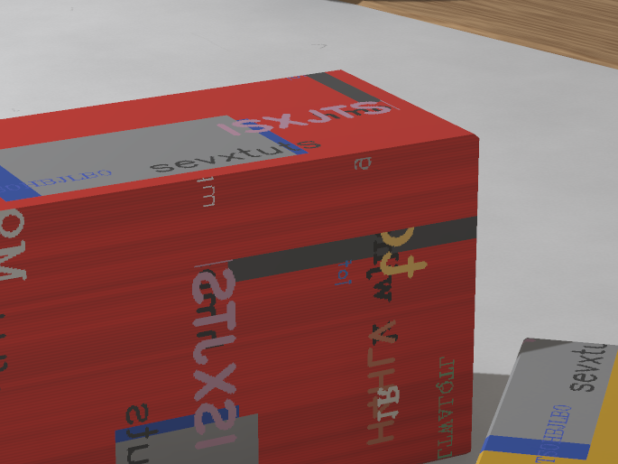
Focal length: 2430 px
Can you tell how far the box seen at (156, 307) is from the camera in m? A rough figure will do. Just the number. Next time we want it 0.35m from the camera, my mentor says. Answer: 0.49
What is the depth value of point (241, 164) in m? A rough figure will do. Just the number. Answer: 0.5
